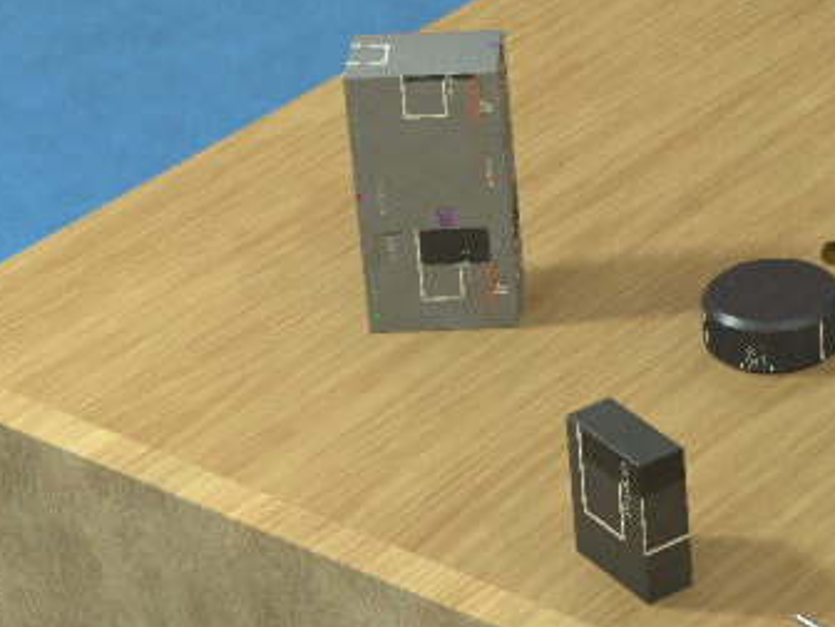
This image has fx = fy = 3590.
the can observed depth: 2.09 m
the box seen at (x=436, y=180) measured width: 0.09 m
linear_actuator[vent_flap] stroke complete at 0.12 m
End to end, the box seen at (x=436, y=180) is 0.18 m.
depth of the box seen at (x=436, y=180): 2.09 m
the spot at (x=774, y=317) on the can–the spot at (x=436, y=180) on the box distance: 0.21 m
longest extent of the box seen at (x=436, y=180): 0.18 m
